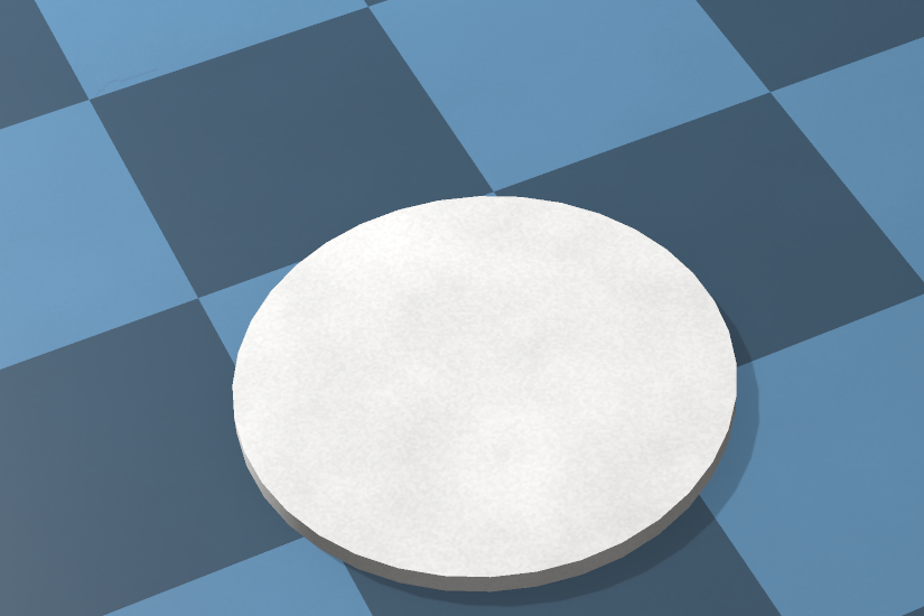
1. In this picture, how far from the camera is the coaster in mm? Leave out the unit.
454
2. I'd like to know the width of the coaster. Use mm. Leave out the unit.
87
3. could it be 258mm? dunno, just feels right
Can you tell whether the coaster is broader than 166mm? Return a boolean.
false
